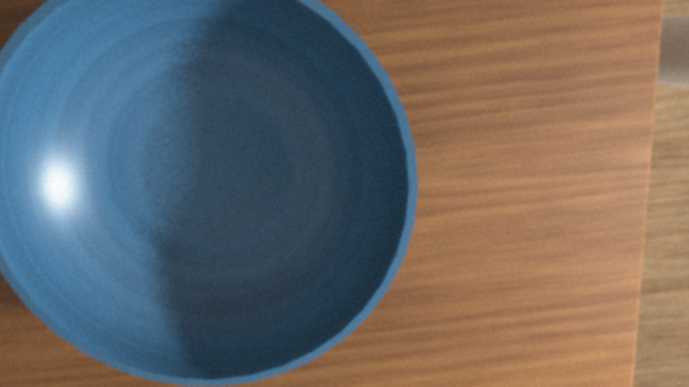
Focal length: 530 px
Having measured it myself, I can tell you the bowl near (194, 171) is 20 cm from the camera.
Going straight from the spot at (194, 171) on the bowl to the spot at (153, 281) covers 4.6 cm.
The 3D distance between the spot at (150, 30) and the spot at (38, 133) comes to 5.2 cm.
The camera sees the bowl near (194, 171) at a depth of 20 cm.
